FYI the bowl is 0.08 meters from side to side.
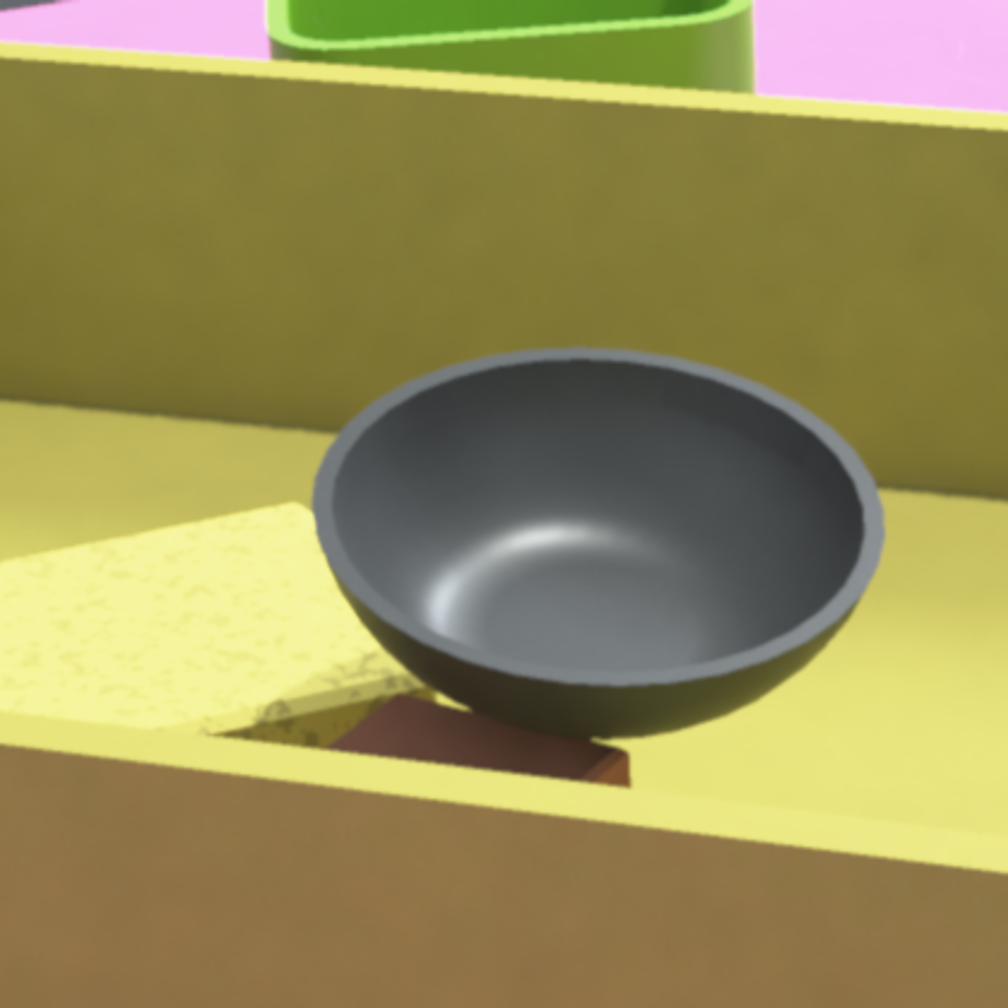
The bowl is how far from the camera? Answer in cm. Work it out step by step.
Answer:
True size = 8.0 cm, as given
Opposite edges: (321, 544), (881, 544)
Size in pixels = 881 - 321 = 560 px
Focal length ≈ 4080 px
Distance = focal length · true size / size in pixels = 4080 · 8.0 / 560 = 58.3 cm
